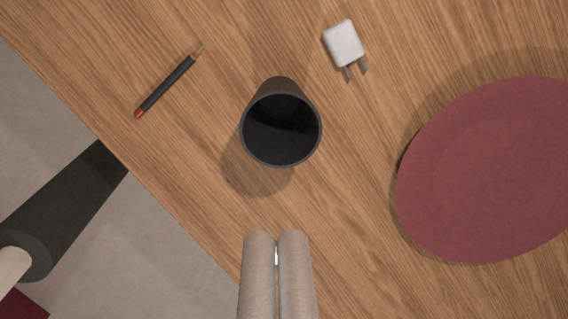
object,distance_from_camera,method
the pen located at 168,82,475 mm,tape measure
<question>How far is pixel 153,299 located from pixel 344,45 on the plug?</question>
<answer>It comes to 1806 mm.</answer>
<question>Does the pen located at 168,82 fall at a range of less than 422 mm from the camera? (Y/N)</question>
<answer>N.</answer>
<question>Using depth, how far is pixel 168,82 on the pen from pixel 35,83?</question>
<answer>I get 1223 mm.</answer>
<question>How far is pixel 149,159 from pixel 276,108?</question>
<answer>I get 200 mm.</answer>
